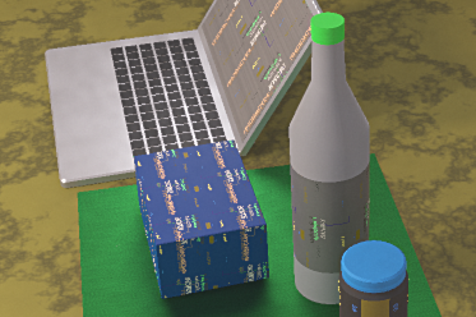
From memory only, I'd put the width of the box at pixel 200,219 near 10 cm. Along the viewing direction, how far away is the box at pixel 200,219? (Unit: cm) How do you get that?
Actual size: about 11.7 cm
Opposite edges: (145, 228), (259, 205)
Size in the image = sqrt((259 - 145)^2 + (228 - 205)^2) = 116 px
Focal length: about 1220 px
Distance from the camera = focal length * actual size / size in the image = 1220 * 11.7 / 116 = 123.1 cm
